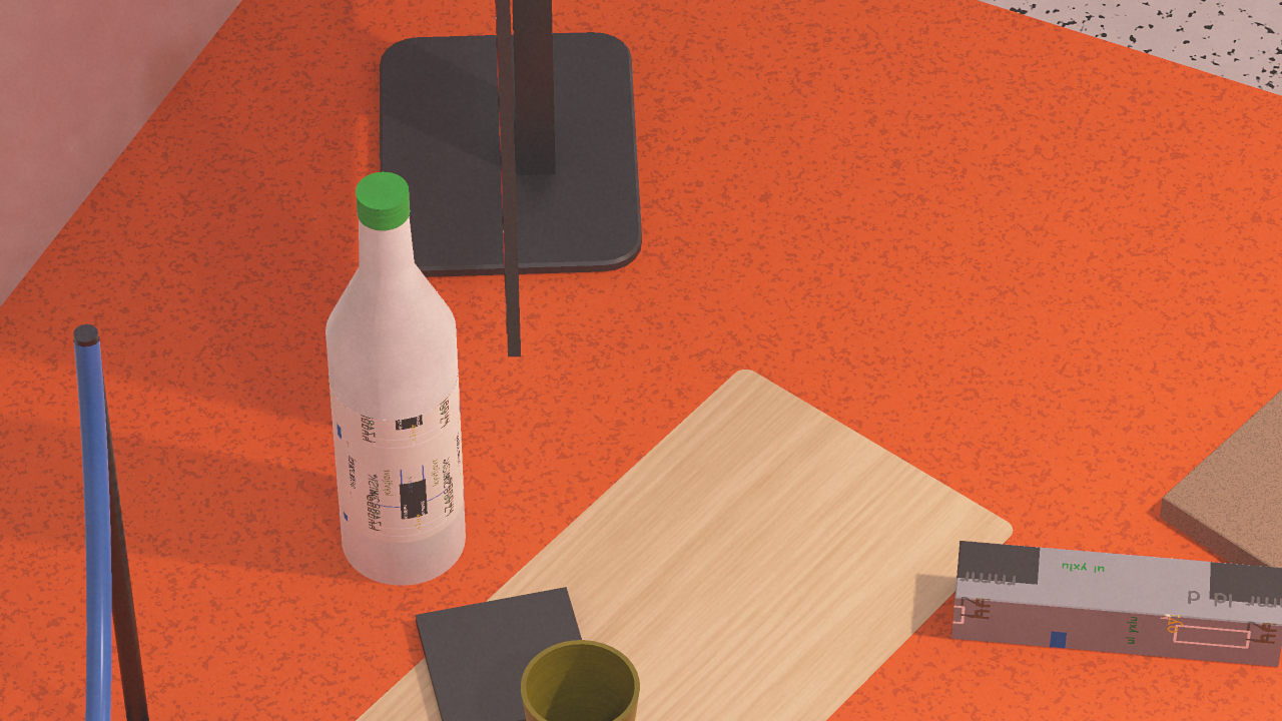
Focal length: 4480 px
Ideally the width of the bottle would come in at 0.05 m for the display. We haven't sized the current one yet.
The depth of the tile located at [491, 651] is 2.67 m.
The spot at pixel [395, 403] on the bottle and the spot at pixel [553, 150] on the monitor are 0.38 m apart.
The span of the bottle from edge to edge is 0.07 m.
